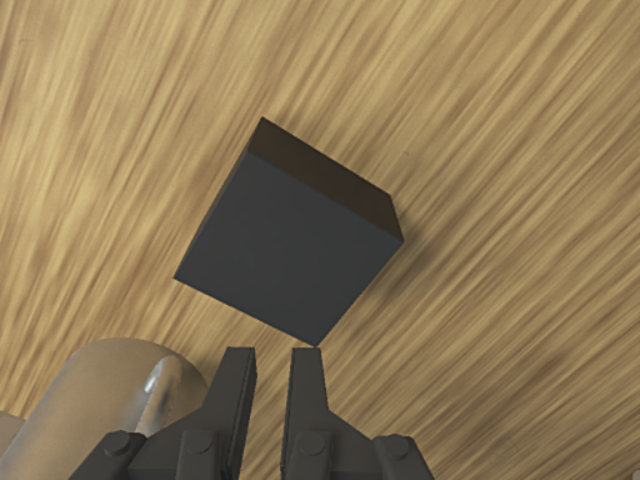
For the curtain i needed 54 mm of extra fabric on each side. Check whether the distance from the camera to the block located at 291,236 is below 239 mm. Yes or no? yes
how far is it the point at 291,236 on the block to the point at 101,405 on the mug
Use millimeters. 127
